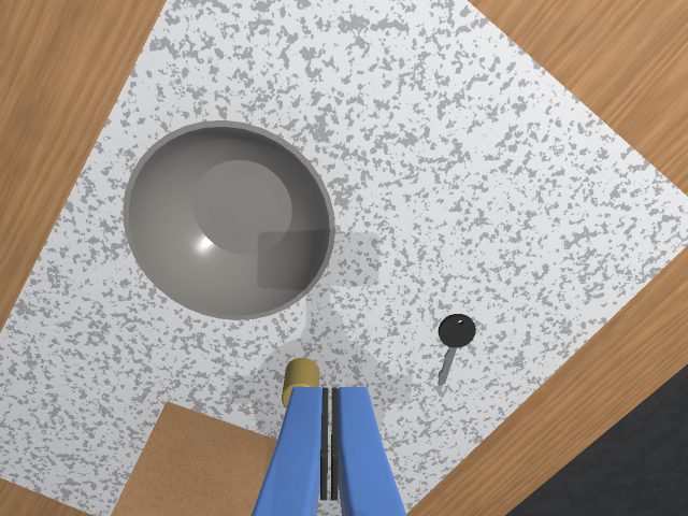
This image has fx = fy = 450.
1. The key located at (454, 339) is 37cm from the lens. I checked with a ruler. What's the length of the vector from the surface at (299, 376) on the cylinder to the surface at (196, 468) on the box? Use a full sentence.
As the crow flies, the surface at (299, 376) on the cylinder to the surface at (196, 468) on the box is 10cm.
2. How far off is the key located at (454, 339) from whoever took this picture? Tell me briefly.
The depth of the key located at (454, 339) is 37cm.
